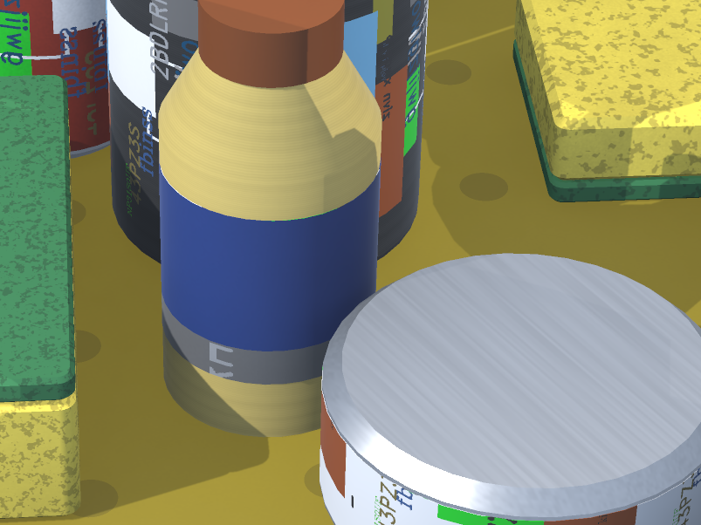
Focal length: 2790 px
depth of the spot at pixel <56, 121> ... 0.637 m.
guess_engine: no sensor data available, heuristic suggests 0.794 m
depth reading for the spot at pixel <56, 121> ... 0.637 m.
